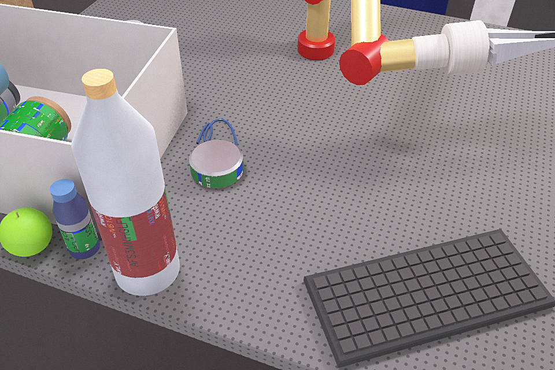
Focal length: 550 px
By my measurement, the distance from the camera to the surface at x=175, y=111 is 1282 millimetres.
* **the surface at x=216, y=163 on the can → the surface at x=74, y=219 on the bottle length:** 318 millimetres.
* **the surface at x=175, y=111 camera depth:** 1282 millimetres.
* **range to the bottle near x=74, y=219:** 969 millimetres.
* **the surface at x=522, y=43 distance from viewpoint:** 1101 millimetres.
